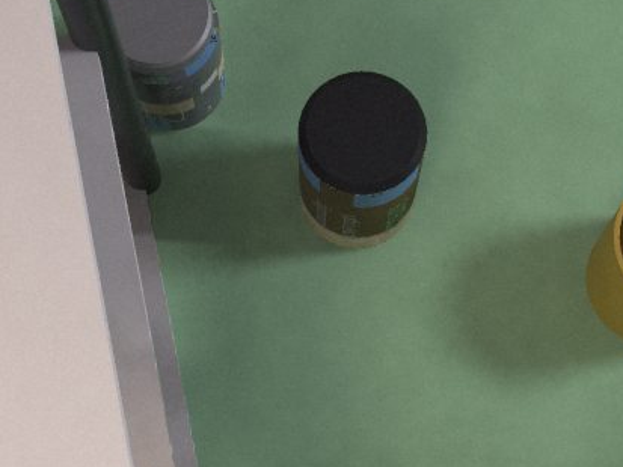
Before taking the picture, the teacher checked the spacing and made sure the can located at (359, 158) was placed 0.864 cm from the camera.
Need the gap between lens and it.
It looks closer to 0.864 metres, so I'd double-check that 0.864 cm.

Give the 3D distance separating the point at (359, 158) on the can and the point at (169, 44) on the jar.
around 0.121 metres

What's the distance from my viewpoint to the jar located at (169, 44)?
around 0.897 metres

